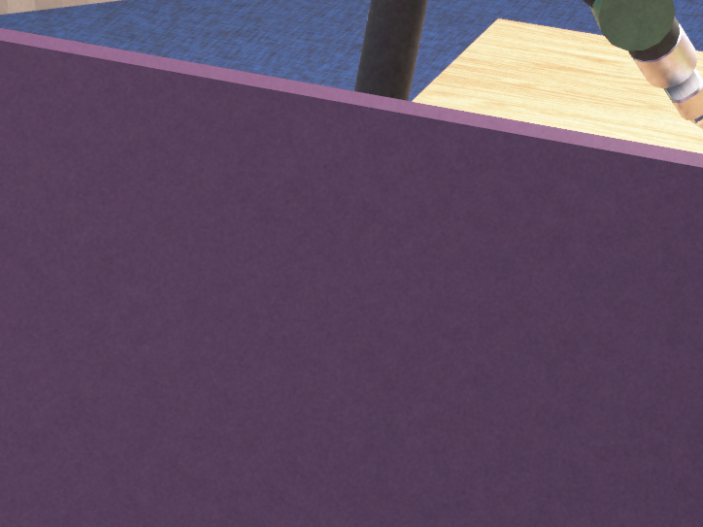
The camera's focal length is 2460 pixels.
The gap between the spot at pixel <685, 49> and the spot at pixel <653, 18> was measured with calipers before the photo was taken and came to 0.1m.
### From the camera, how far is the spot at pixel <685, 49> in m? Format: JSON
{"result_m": 2.66}

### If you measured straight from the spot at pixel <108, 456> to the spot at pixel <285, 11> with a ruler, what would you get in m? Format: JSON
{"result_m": 3.64}

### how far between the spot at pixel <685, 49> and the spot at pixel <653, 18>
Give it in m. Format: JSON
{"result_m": 0.1}

